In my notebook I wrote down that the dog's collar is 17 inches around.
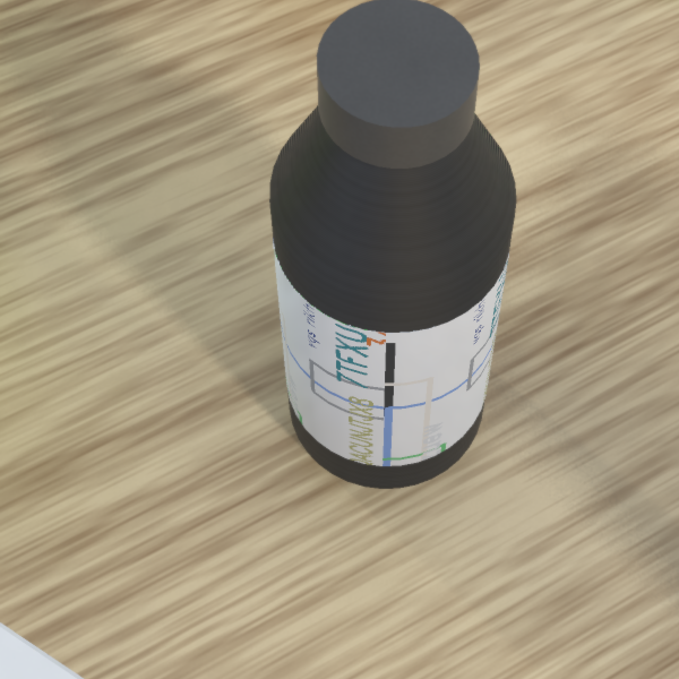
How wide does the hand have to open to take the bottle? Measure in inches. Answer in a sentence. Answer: The span of the bottle from edge to edge is 2 inches.
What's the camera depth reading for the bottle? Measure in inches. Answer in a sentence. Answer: The bottle is at a depth of 11.8 inches.
